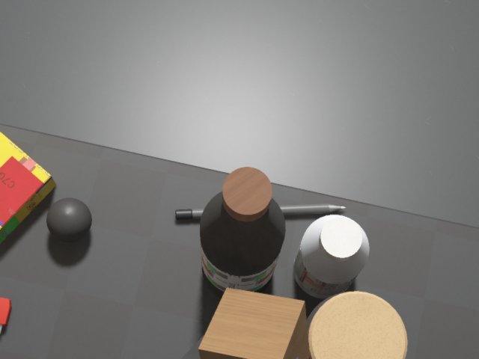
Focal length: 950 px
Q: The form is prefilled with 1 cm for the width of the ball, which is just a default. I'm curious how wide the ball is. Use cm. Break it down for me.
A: Depth ~ 77.0 cm
Opposite edges: (46, 219), (91, 219)
Size in the image = 91 - 46 = 45 px
Actual size = depth * size in the image / focal length = 77.0 * 45 / 950 = 3.6 cm
